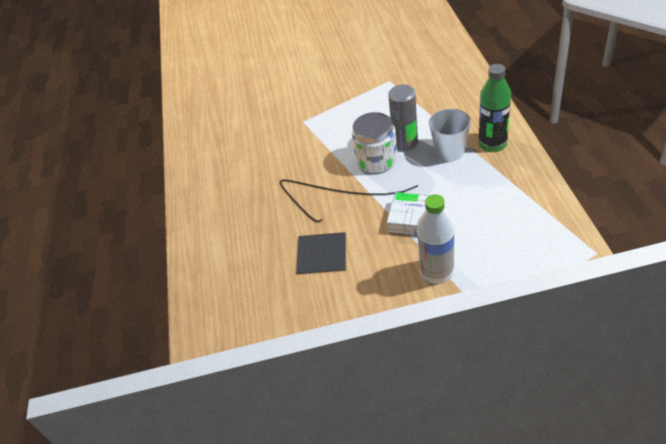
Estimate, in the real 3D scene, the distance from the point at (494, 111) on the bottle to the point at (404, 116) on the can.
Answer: around 17.2 cm
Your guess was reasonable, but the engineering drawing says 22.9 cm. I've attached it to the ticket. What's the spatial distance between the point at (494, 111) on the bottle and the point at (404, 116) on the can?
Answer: 22.9 cm
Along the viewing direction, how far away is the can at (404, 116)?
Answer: around 169.9 cm
